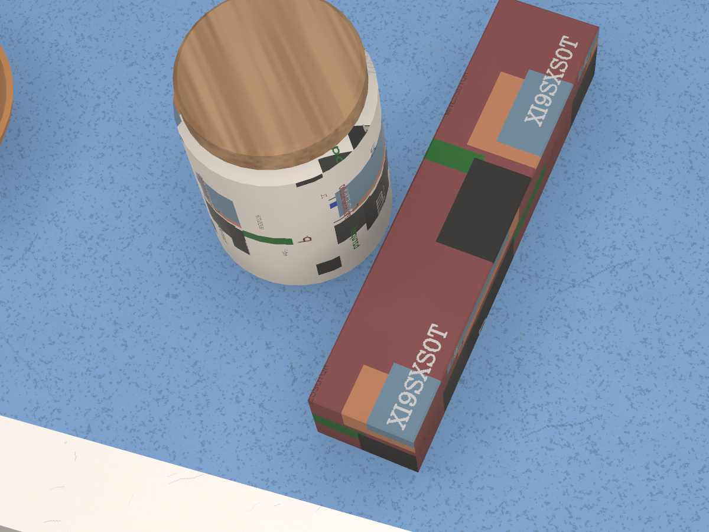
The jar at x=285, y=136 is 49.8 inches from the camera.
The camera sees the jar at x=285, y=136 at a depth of 49.8 inches.
